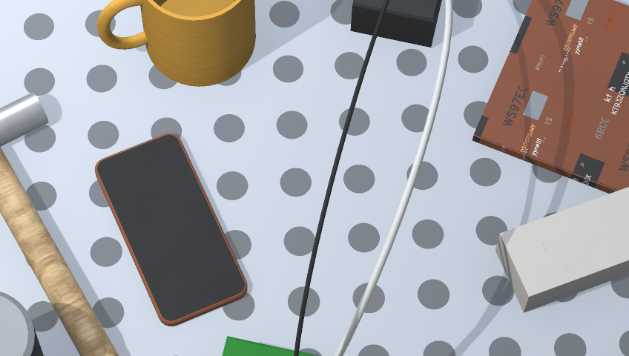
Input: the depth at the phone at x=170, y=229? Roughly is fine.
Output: ~154 cm
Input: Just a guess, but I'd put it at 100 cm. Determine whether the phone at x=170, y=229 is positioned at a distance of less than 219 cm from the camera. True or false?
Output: True
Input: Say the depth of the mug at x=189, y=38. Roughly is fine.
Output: ~153 cm
